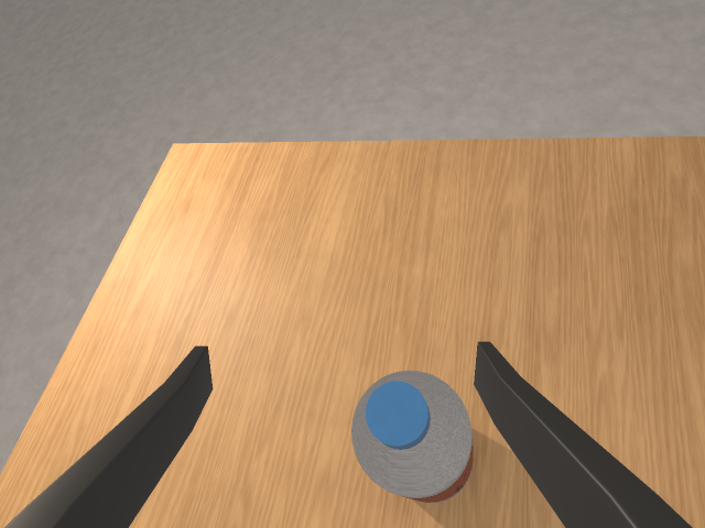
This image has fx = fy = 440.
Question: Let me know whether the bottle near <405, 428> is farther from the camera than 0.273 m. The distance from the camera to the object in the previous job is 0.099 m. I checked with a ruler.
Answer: no

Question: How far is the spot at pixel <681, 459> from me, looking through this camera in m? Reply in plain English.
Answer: Looks like 0.306 m.

